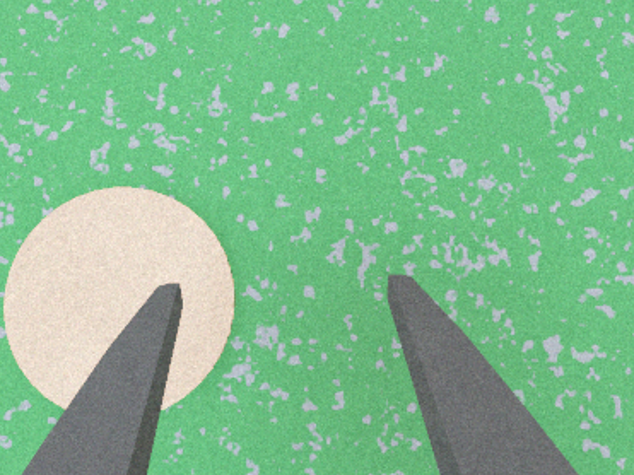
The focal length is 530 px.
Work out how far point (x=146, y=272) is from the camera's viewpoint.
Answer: 20.7 cm.
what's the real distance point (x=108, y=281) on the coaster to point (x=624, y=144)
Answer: 21.9 cm.
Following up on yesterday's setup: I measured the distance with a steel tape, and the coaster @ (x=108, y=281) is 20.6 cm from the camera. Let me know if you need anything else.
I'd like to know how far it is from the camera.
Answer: 20.6 cm.
